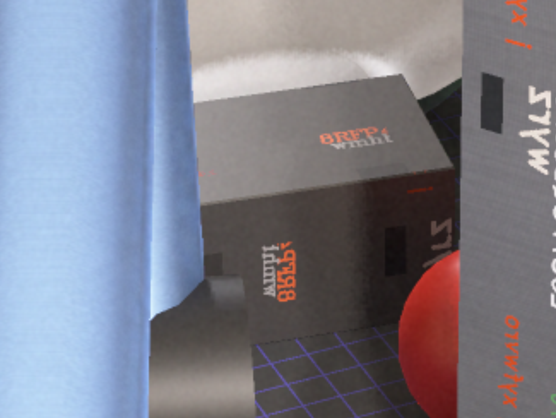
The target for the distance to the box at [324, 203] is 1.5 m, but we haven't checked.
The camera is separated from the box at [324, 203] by 1.374 m.
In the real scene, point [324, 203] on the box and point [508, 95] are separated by 0.291 m, point to point.
